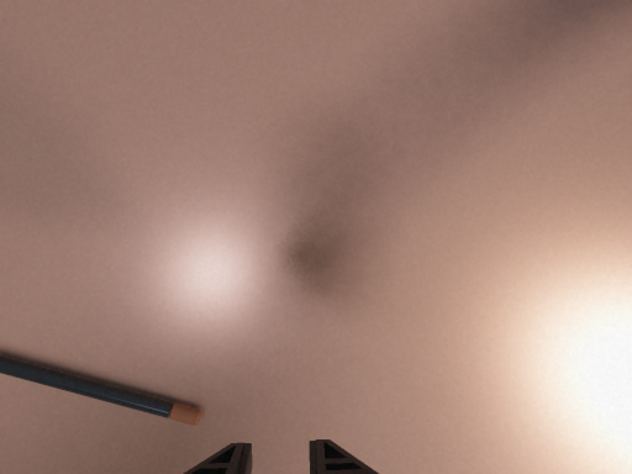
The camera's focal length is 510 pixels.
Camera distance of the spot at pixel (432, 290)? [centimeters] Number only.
22.6
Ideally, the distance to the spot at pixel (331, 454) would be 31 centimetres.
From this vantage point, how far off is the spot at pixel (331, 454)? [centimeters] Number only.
13.2
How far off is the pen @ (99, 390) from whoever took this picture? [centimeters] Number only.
22.8
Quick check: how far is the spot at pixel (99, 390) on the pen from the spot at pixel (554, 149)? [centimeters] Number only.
22.7
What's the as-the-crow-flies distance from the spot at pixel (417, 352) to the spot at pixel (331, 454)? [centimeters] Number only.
10.8
